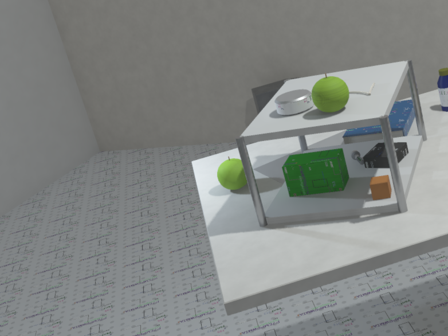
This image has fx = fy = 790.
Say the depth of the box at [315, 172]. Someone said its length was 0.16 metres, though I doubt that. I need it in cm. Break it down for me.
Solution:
Real size ≈ 14.5 cm
Opposite edges: (284, 177), (346, 168)
Size in pixels = sqrt((346 - 284)^2 + (177 - 168)^2) = 63 px
Distance = focal length * real size / size in pixels = 790 * 14.5 / 63 = 181.8 cm
